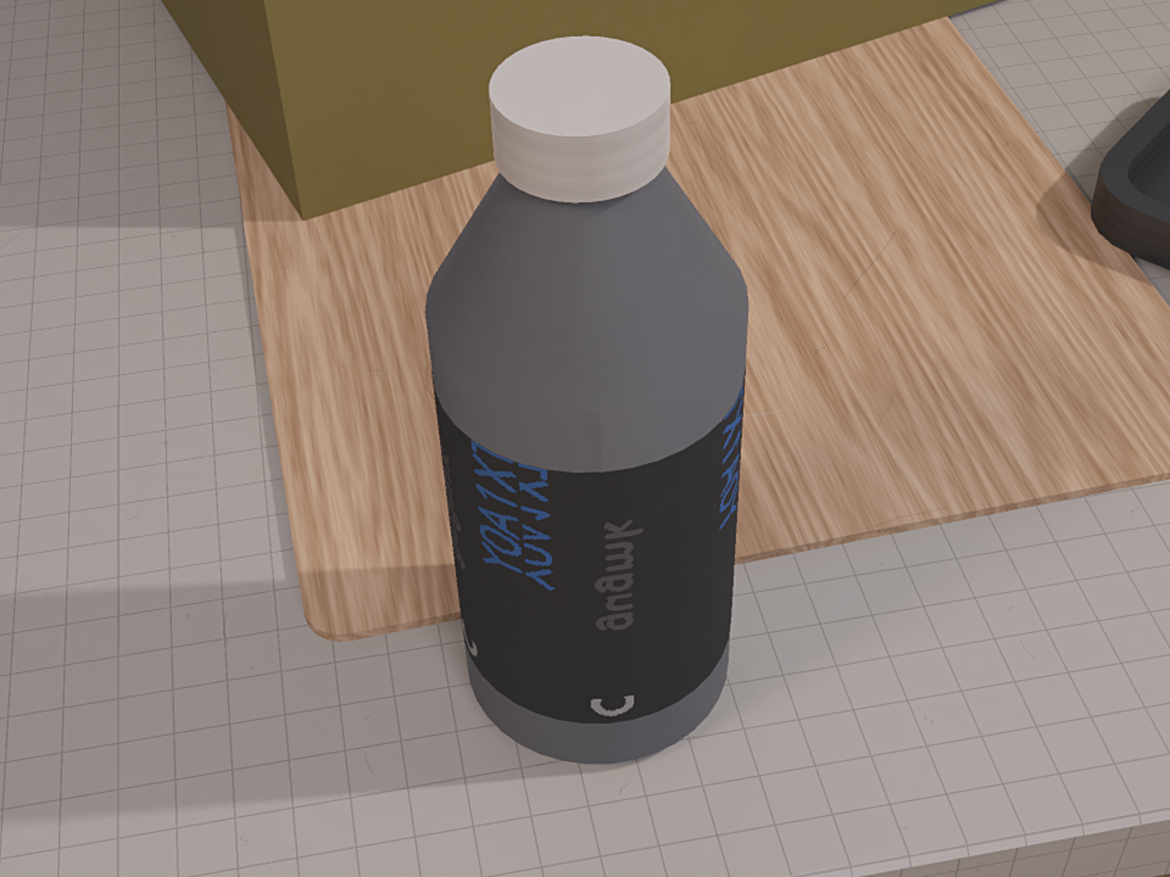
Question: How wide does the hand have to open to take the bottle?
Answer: 5.7 centimeters

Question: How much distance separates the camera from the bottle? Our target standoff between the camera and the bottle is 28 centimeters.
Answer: 29 centimeters

